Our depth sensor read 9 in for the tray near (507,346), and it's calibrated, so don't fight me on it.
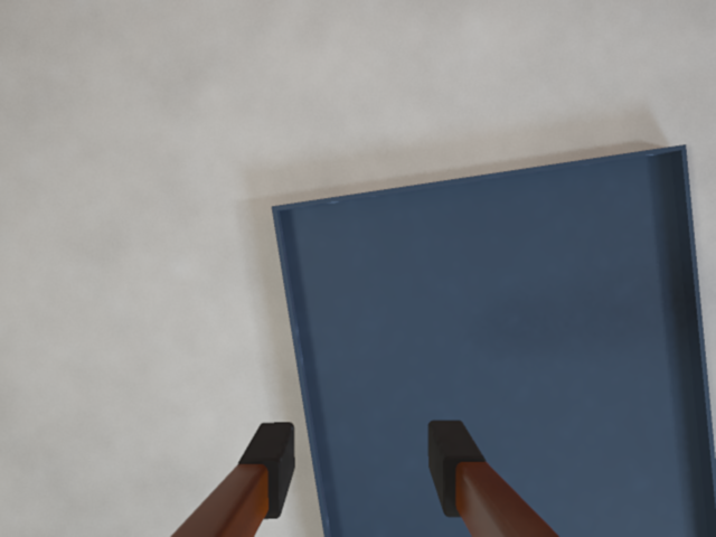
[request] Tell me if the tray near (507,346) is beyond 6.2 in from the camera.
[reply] yes
